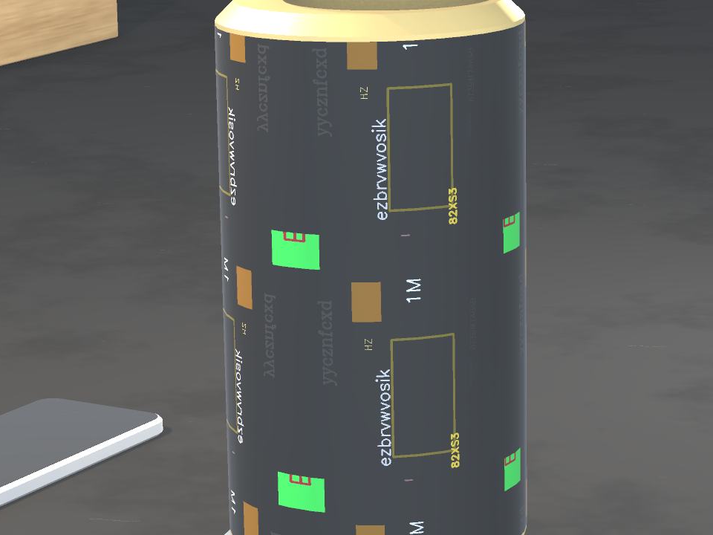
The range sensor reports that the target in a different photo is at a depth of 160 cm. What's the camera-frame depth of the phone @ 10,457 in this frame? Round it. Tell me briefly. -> Somewhere near 109 cm.
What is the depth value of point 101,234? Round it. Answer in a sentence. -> It's roughly 158 cm from the lens.
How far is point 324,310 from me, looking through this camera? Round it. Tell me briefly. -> Estimated at 51 cm.
